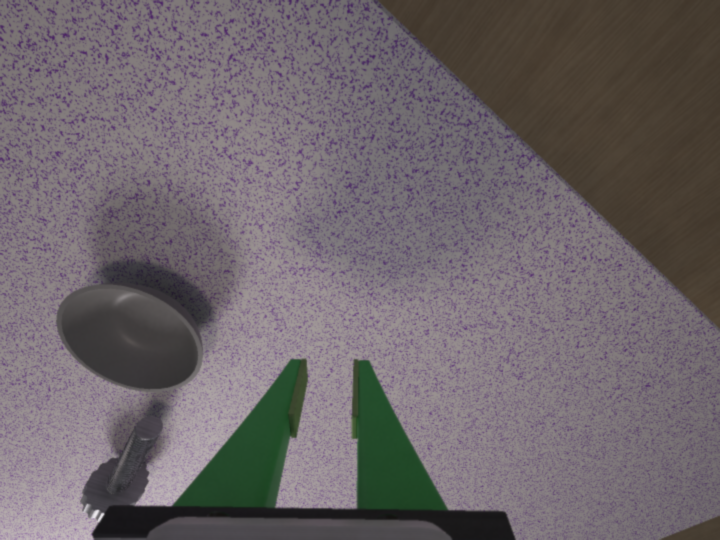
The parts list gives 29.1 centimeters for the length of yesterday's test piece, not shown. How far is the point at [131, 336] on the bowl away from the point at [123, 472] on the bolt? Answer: approx. 12.8 centimeters
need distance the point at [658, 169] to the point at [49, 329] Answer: approx. 128.9 centimeters
